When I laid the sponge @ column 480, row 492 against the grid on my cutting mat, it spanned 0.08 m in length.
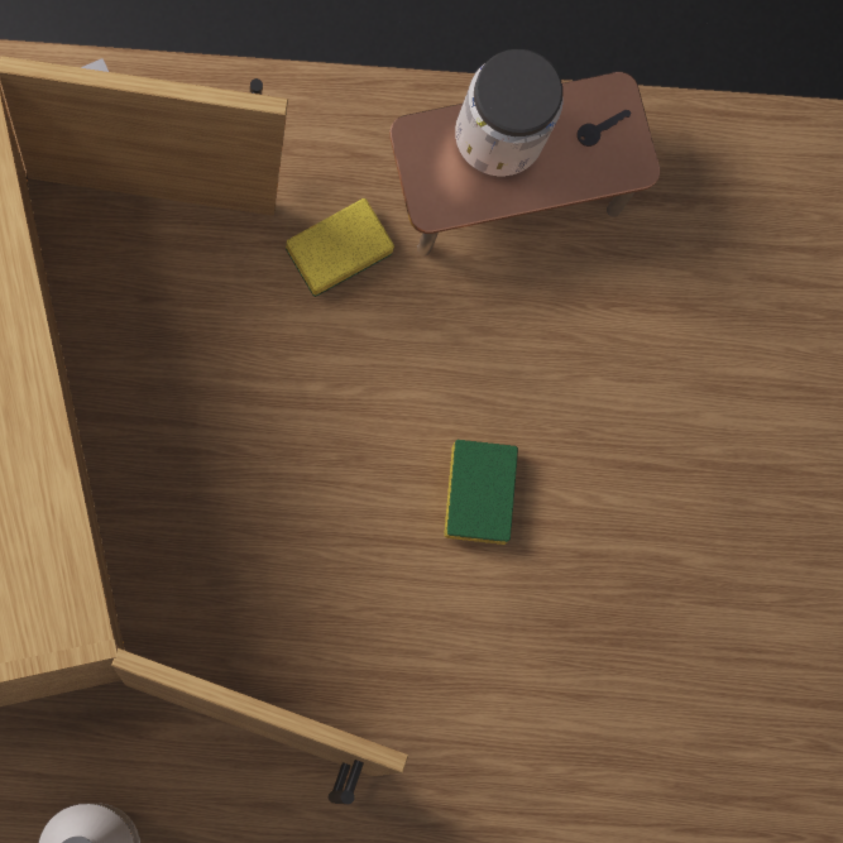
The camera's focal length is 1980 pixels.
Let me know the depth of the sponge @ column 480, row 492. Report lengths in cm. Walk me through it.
Real span ≈ 8.0 cm (from the question)
Edges: (476, 542), (485, 442)
Span in pixels = √((485 − 476)² + (542 − 442)²) = 100 px
Depth = focal length × real span / span in pixels = 1980 × 8.0 / 100 = 158.4 cm
